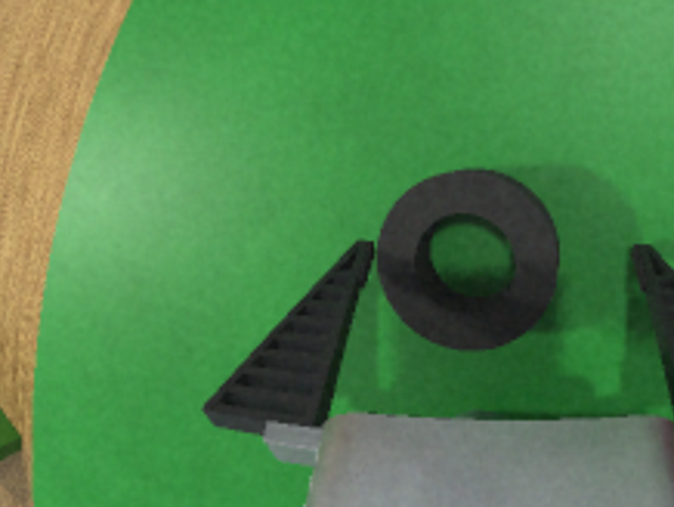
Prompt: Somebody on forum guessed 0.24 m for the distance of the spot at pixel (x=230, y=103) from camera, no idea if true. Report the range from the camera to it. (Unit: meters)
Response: About 0.207 m.

